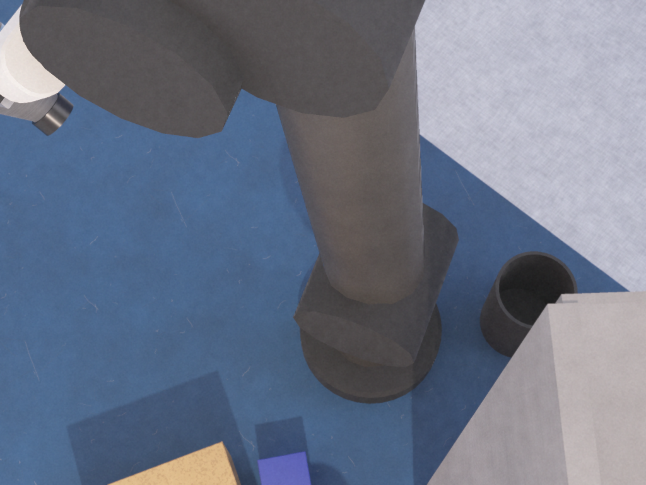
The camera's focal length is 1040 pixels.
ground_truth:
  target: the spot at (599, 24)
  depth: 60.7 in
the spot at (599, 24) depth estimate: 60.7 in
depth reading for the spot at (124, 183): 31.4 in
